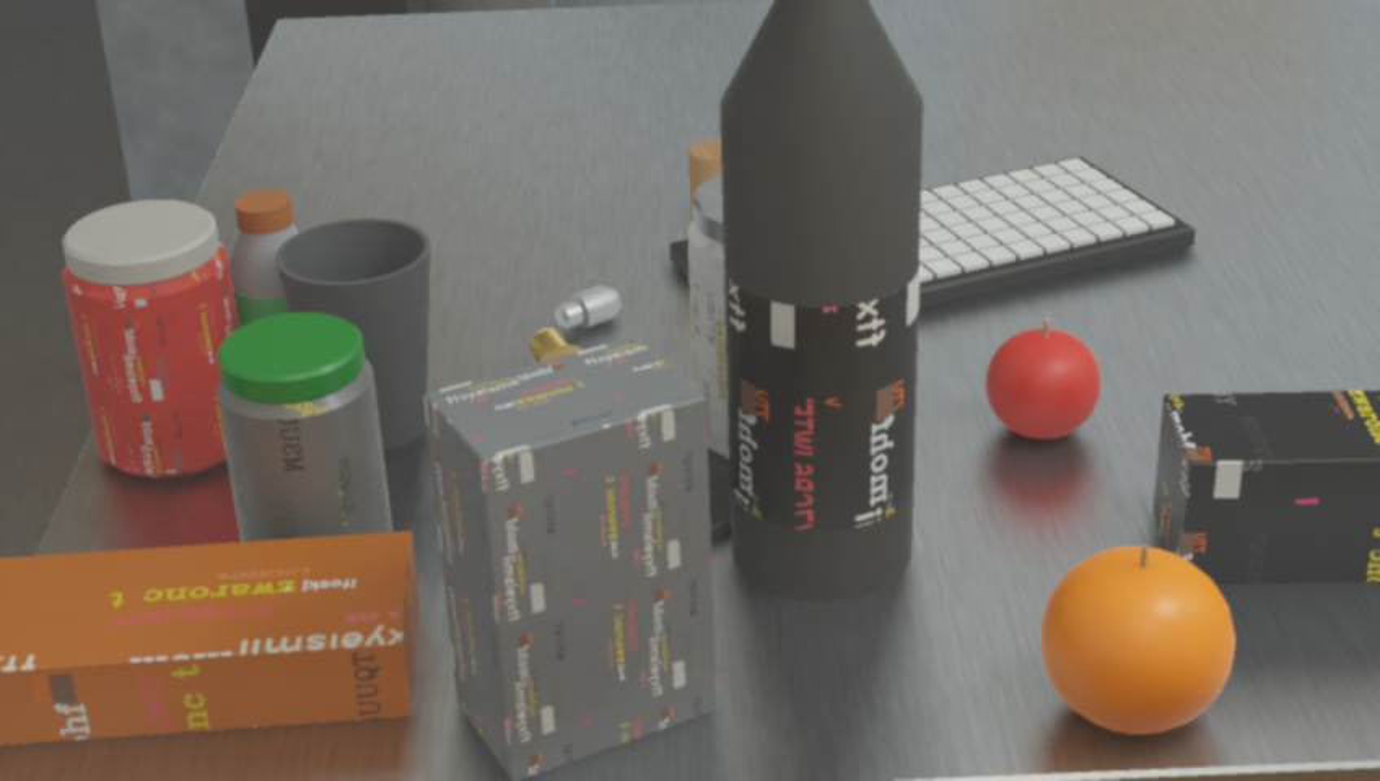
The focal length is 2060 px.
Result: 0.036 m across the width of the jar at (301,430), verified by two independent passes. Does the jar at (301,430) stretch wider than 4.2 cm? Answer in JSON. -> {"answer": false}
